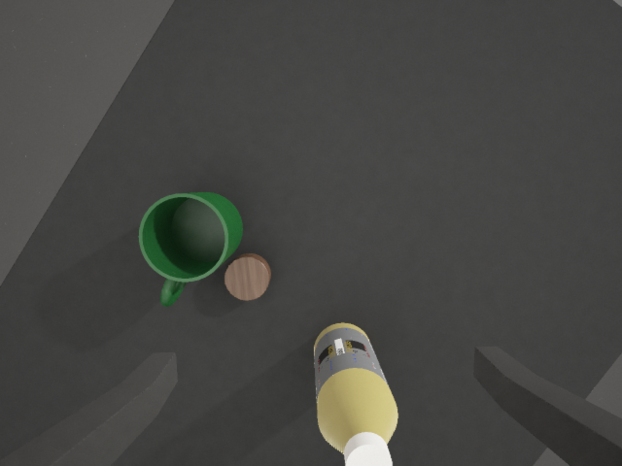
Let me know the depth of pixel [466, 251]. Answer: Approximately 17.1 in.
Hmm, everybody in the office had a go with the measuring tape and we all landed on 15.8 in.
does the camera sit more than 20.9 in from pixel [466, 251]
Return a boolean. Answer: False
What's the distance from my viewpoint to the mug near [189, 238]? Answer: Approximately 15.4 in.
